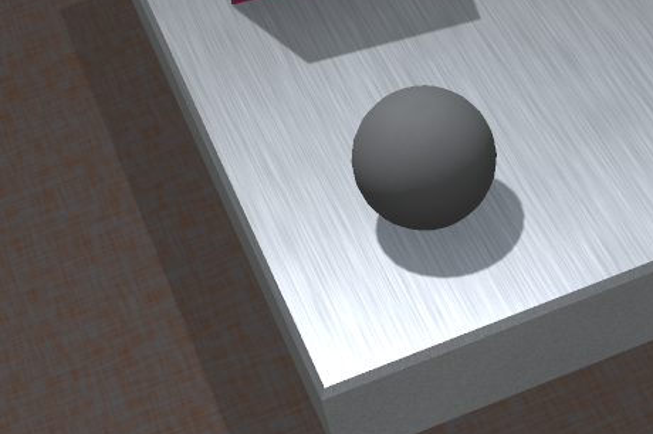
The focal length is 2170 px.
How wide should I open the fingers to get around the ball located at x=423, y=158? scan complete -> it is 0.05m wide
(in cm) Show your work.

Physical span: about 5.0 cm (your figure)
No estimate is needed, so the answer is 5.0 cm.
